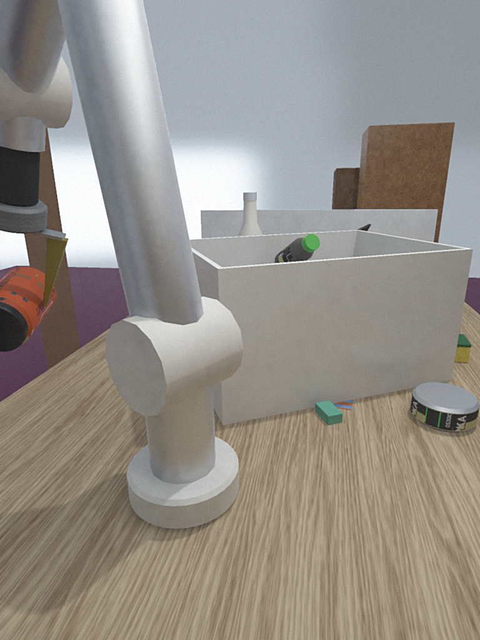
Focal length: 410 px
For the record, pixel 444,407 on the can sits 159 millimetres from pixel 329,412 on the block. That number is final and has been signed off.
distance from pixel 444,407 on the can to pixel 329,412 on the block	159 millimetres
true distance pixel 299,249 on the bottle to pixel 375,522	494 millimetres
